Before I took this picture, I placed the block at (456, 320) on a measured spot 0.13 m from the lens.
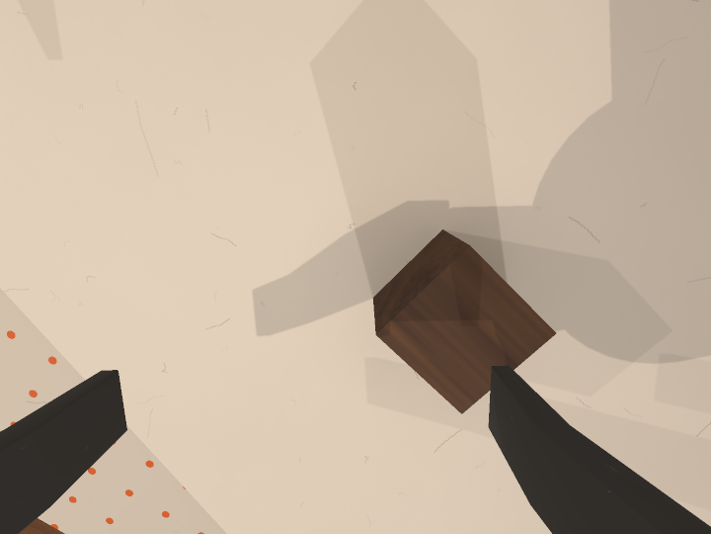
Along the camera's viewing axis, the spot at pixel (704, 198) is 0.16 m out.
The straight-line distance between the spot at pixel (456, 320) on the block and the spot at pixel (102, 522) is 0.23 m.
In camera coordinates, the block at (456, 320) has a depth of 0.13 m.
